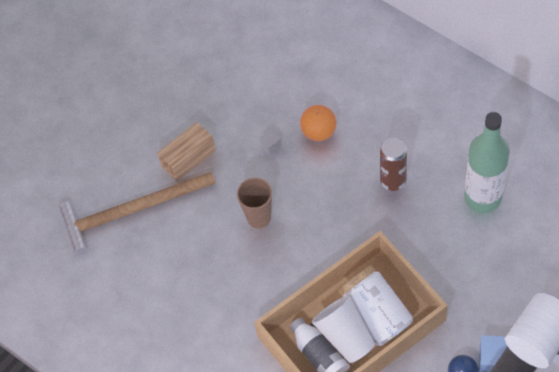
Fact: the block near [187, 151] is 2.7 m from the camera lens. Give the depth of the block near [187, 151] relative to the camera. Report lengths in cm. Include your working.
Distance from the camera: about 270.0 cm, as given
No estimate is needed, so the answer is 270.0 cm.
